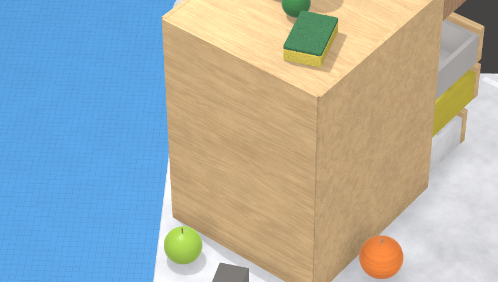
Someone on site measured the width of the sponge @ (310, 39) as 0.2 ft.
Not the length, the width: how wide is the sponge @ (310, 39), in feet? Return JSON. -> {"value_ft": 0.2}
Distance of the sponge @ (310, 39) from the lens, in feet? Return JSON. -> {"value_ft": 7.9}
